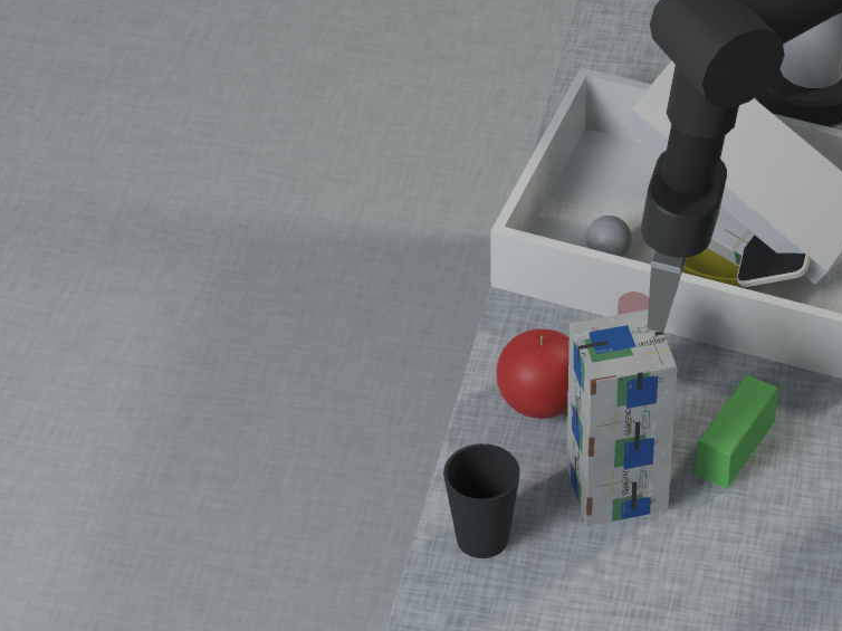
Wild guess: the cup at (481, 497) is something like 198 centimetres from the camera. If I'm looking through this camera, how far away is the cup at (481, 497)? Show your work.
True size ≈ 9.8 cm
Edges: (476, 445), (497, 553)
Size in the image = √((497 - 476)² + (553 - 445)²) = 110 px
Focal length ≈ 2560 px
Distance from the camera = focal length × true size / size in the image = 2560 × 9.8 / 110 = 228.1 cm
